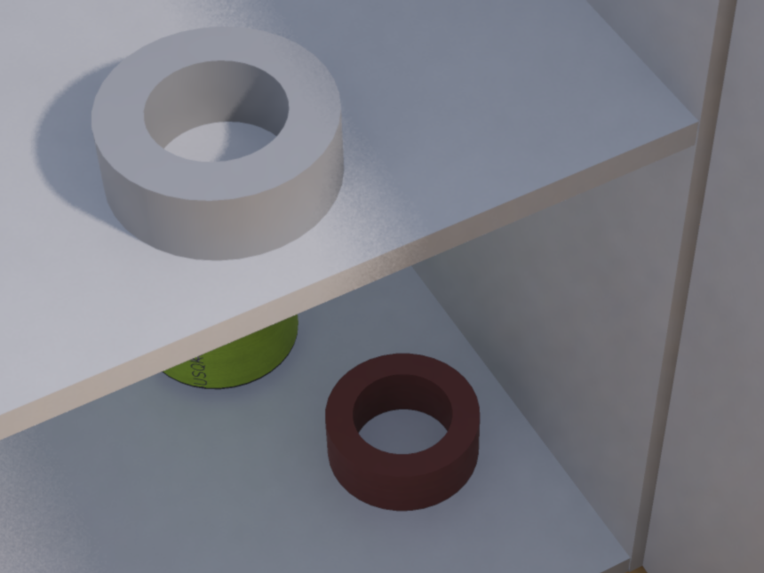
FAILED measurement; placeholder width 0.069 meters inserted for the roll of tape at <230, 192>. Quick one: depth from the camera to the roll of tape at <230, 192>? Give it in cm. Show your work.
Actual size ≈ 5.3 cm
Edges: (97, 152), (341, 134)
Size in the image = √((341 − 97)² + (152 − 134)²) = 245 px
Focal length ≈ 1870 px
Depth = focal length × actual size / size in the image = 1870 × 5.3 / 245 = 40.5 cm
